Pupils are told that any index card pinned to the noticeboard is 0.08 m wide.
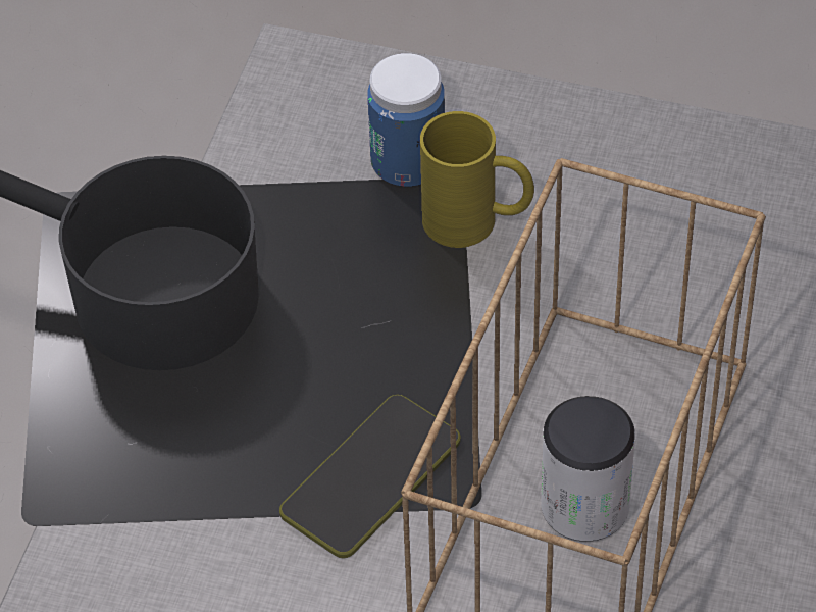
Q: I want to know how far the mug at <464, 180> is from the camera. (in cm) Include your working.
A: Physical size: about 9.8 cm
Endpoints: (422, 180), (532, 177)
Size in the image = sqrt((532 - 422)^2 + (180 - 177)^2) = 110 px
Focal length: about 2570 px
Distance = focal length * physical size / size in the image = 2570 * 9.8 / 110 = 229.0 cm
